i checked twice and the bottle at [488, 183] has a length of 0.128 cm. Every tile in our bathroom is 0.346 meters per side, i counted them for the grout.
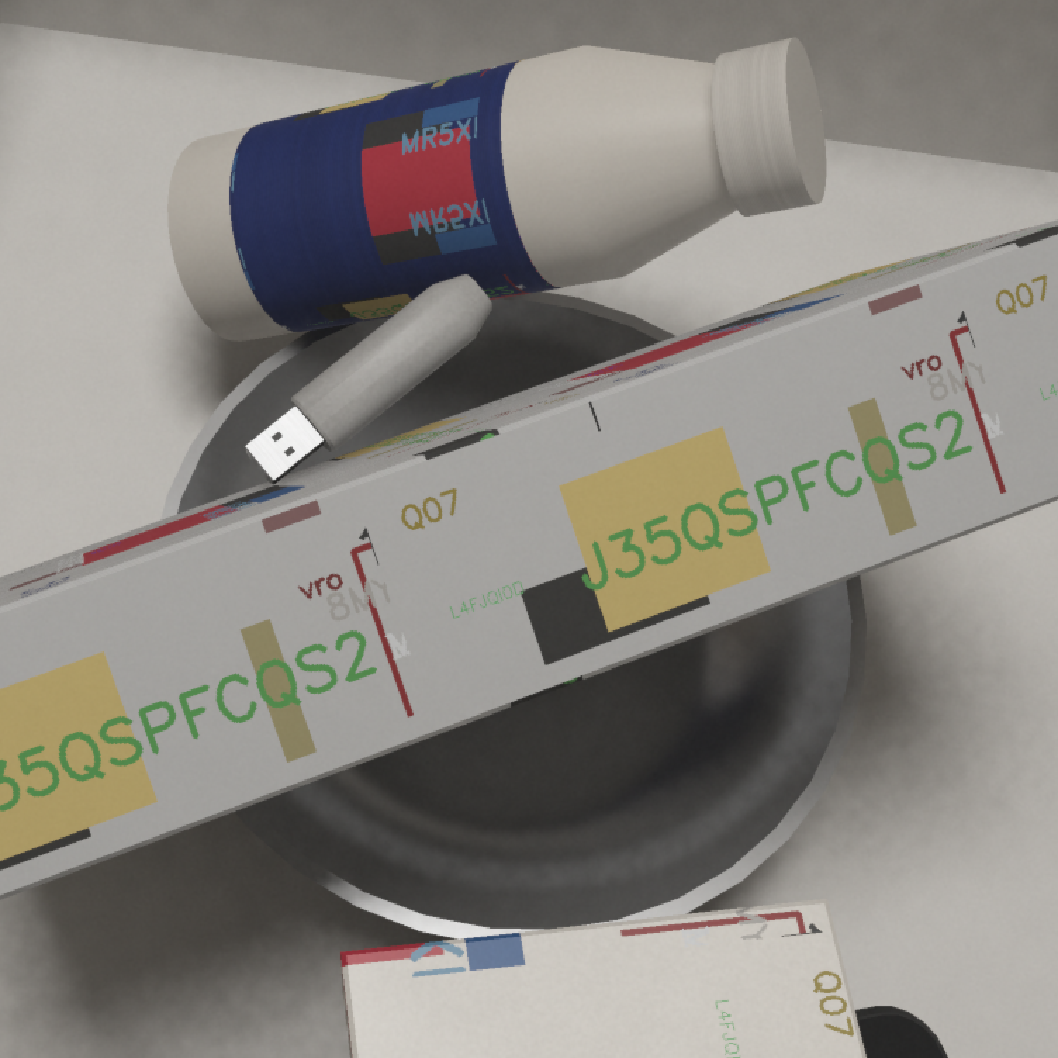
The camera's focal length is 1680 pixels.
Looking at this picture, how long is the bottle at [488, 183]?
Roughly 0.128 meters. The 0.128 cm figure must have the wrong number or unit.
